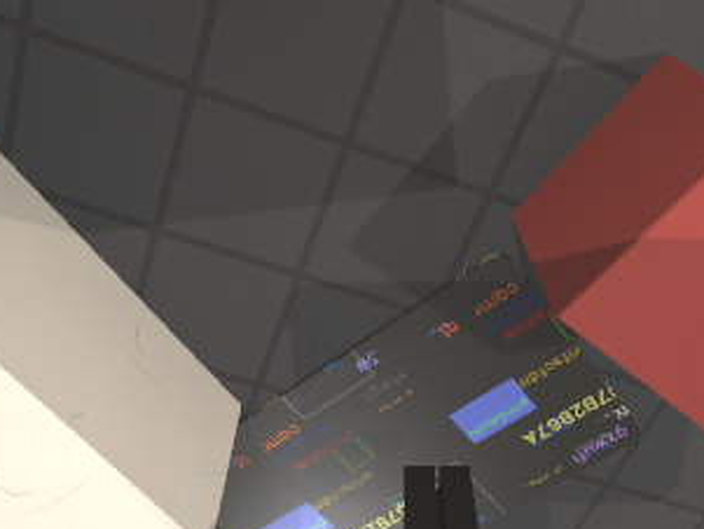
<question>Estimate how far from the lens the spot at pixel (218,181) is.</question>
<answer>13.2 centimetres.</answer>
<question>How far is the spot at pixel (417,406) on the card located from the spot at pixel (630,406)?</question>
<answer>4.3 centimetres.</answer>
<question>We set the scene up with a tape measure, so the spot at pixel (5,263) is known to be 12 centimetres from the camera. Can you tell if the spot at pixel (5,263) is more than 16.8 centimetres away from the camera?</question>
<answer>No.</answer>
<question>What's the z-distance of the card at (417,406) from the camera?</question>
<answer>15.8 centimetres.</answer>
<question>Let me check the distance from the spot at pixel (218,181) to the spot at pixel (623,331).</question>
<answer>7.3 centimetres.</answer>
